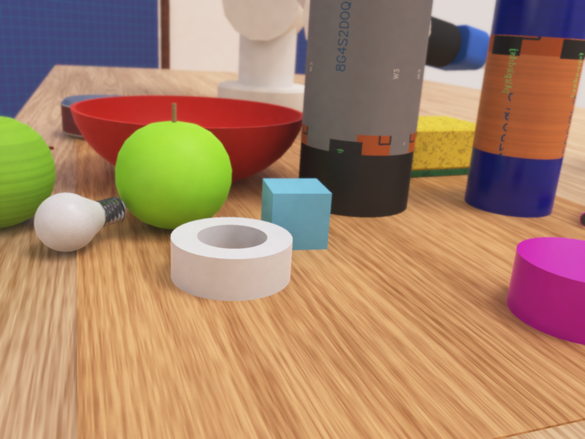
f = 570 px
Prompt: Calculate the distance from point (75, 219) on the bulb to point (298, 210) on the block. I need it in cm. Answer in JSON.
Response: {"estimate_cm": 10.8}

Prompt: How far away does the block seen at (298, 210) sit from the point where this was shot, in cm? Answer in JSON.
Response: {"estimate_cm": 29.3}

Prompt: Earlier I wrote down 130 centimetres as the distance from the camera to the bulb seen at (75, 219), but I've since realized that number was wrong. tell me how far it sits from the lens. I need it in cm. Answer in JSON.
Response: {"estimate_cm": 26.6}

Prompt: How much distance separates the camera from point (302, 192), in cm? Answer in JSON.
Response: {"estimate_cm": 29.2}

